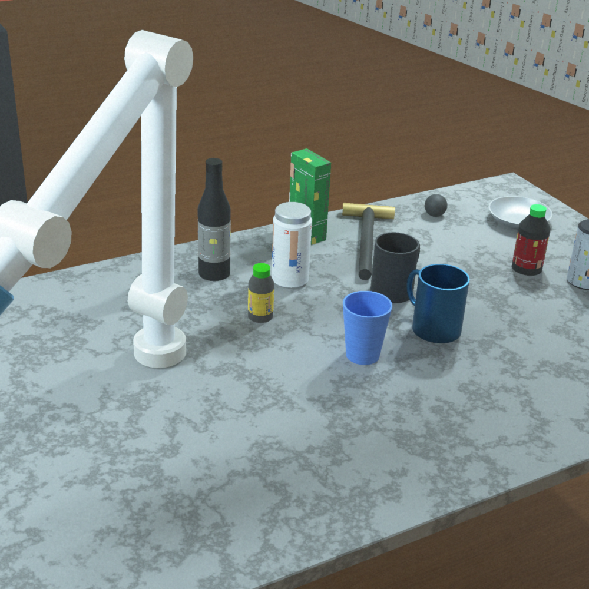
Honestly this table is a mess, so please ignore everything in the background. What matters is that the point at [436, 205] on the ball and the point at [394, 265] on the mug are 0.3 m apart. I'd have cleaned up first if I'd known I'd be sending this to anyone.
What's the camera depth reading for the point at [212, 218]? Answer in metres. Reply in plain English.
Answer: In camera coordinates, the point at [212, 218] has a depth of 1.47 m.
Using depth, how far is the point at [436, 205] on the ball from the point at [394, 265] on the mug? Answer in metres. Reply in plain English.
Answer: The vector from the point at [436, 205] on the ball to the point at [394, 265] on the mug has a length of 0.3 m.
